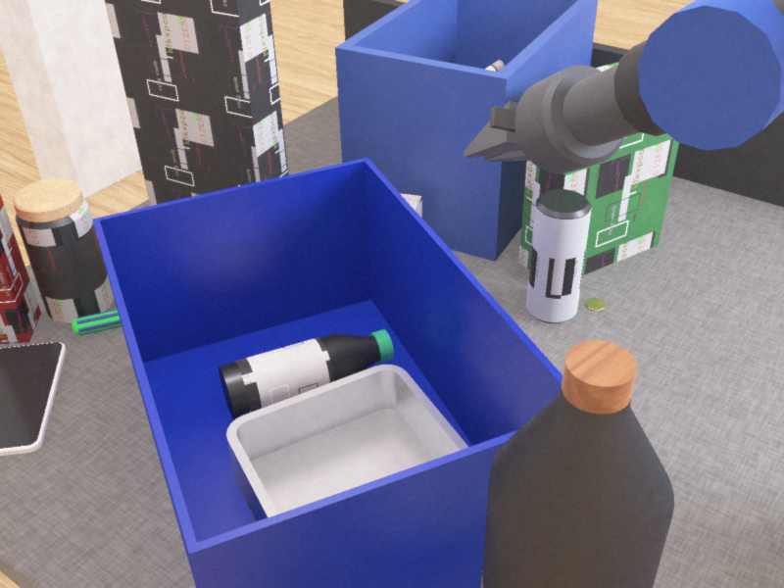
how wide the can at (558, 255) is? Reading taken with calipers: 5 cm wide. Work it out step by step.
Actual span = 5.0 cm (given)
So the width is 5.0 cm.
